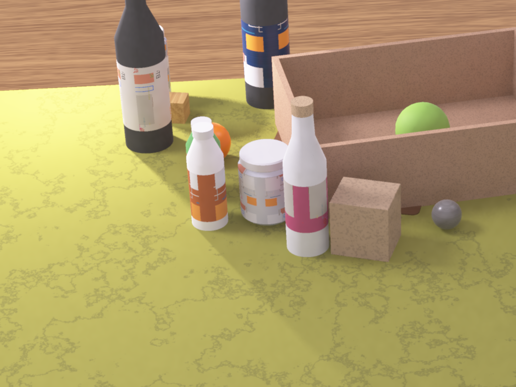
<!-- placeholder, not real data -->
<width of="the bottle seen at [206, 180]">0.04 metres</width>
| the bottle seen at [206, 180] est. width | 0.05 metres |
